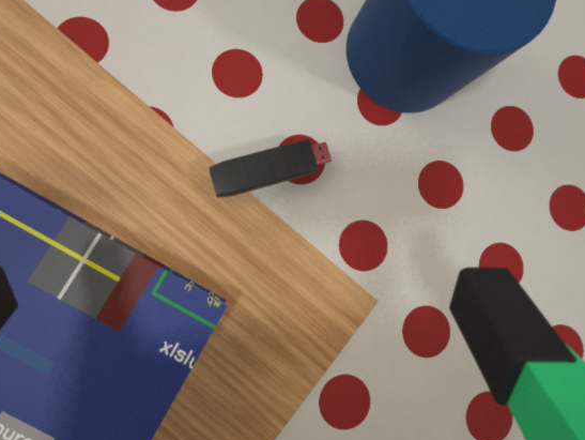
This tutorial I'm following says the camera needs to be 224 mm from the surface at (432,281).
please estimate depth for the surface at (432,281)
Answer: Its depth is about 176 mm.
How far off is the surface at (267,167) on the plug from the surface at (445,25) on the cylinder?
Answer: About 75 mm.
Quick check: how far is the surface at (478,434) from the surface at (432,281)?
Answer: roughly 64 mm
